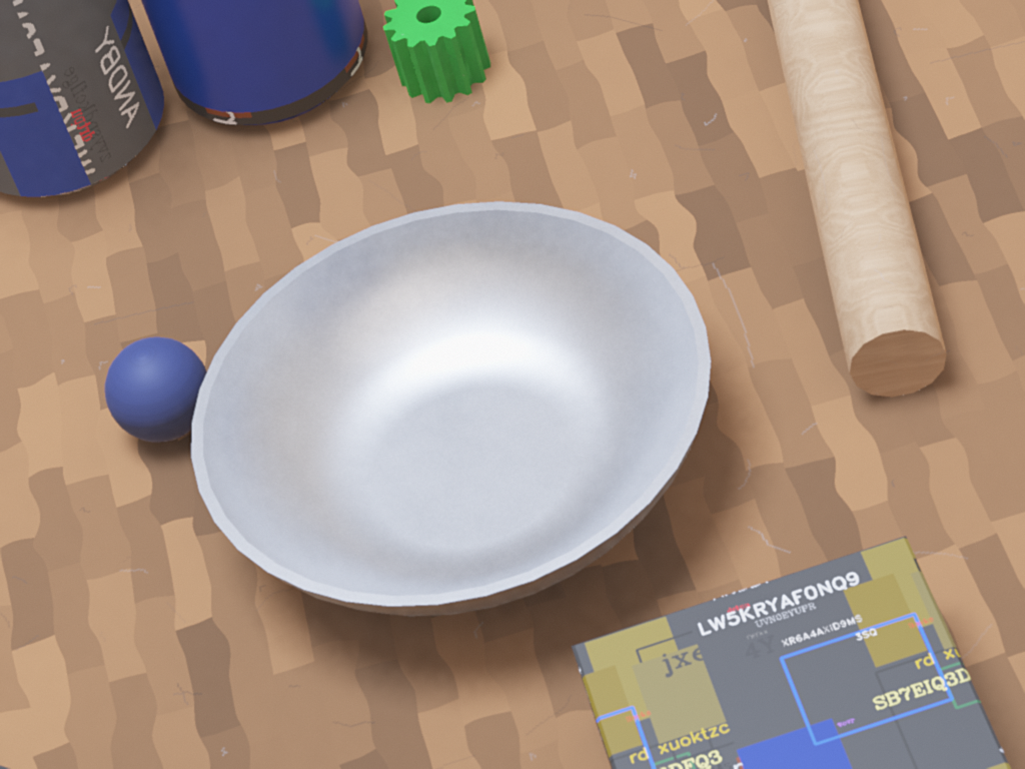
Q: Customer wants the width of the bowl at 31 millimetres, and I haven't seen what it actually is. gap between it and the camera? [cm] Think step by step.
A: Real span ~ 13.3 cm
Edges: (201, 493), (703, 326)
Apparent span = sqrt((703 - 201)**2 + (493 - 326)**2) = 529 px
Focal length ~ 3100 px
Distance from the camera = focal length * real span / apparent span = 3100 * 13.3 / 529 = 77.9 cm
